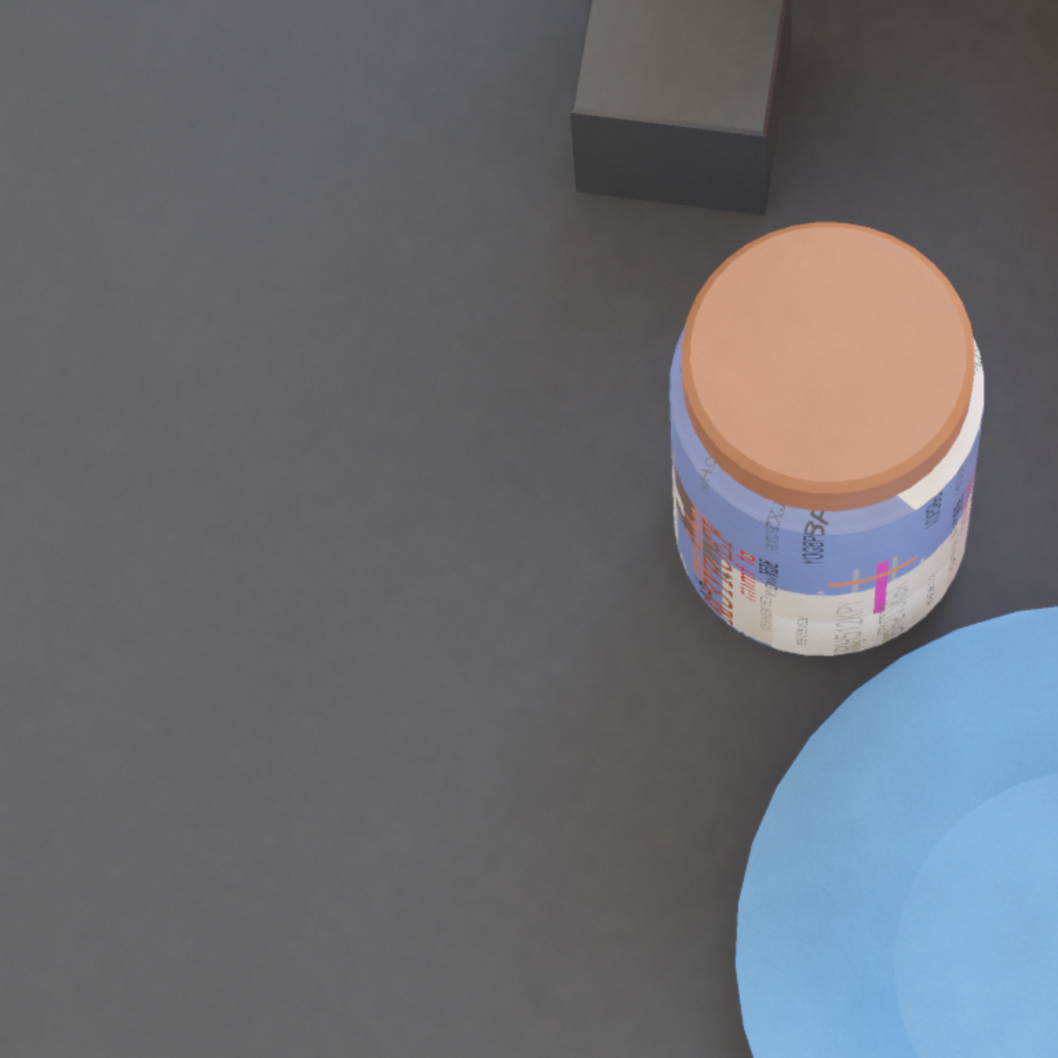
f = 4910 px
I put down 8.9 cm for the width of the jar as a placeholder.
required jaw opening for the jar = 6.8 cm
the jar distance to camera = 107.3 cm
